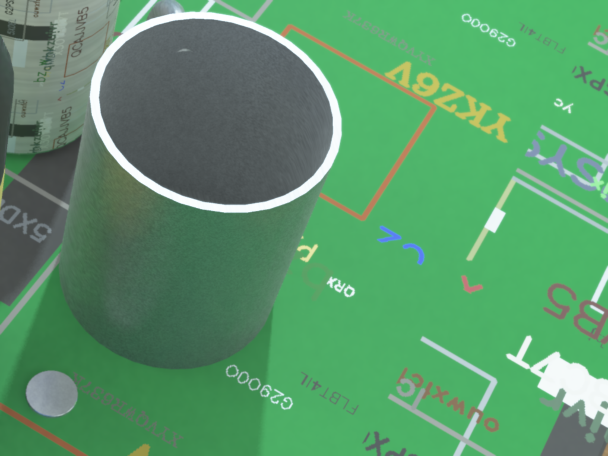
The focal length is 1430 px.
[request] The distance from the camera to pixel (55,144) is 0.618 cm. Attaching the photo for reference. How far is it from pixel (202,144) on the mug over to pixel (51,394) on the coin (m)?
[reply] 0.122 metres
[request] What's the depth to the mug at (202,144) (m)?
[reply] 0.6 metres
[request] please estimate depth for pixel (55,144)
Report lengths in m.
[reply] It looks closer to 0.618 metres, so I'd double-check that 0.618 cm.
